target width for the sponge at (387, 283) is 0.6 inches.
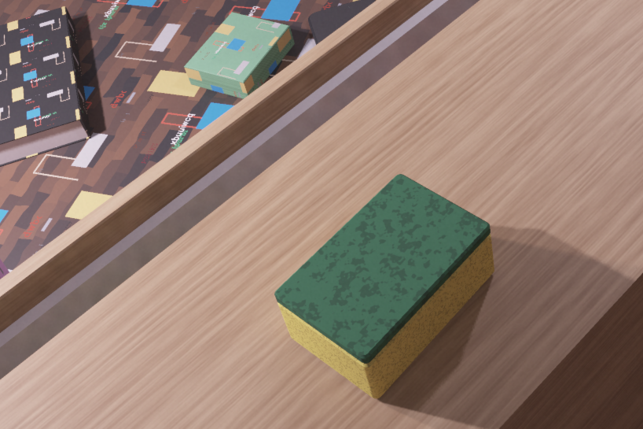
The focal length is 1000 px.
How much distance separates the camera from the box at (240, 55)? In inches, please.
37.5 inches
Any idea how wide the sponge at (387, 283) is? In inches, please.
2.5 inches
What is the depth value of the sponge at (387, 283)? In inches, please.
17 inches
